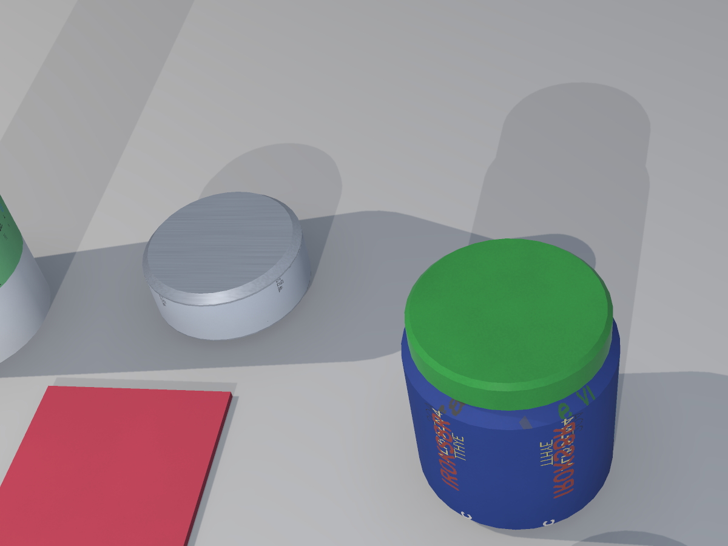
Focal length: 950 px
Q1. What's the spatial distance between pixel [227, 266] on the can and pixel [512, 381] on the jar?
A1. around 19.7 centimeters

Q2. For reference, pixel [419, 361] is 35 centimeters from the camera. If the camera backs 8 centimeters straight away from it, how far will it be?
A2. 43 centimeters

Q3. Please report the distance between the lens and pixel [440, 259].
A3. around 37.8 centimeters

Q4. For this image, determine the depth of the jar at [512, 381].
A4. around 33 centimeters

